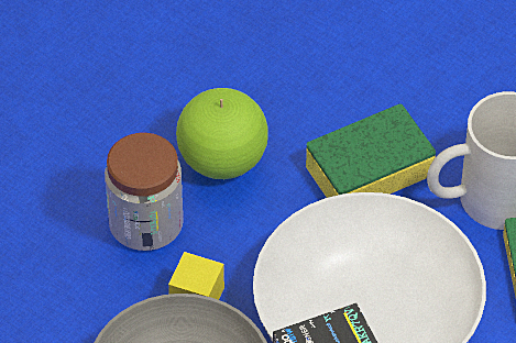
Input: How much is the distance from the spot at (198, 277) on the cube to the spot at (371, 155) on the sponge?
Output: 20 cm
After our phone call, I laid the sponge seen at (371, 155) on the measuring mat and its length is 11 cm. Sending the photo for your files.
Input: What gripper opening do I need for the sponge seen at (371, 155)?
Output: 7 cm
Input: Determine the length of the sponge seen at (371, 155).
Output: 11 cm
